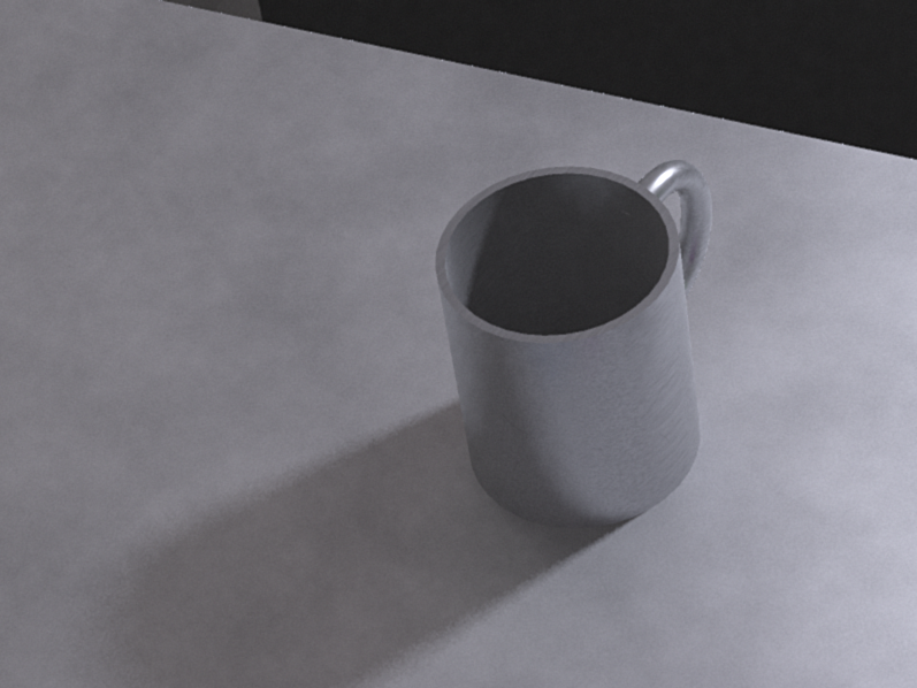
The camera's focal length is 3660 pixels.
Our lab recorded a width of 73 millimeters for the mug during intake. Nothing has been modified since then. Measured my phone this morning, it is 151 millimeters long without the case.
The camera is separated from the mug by 1099 millimeters.
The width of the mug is 73 millimeters.
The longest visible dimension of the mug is 113 millimeters.
